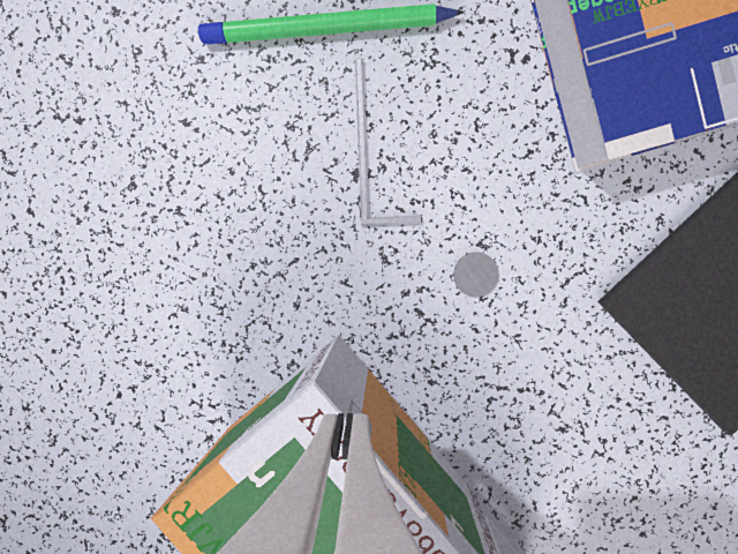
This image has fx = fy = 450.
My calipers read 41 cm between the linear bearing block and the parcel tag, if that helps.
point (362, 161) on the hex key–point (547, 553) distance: 23.5 cm
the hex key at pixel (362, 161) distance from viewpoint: 23.1 cm
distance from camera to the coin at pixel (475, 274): 23.5 cm
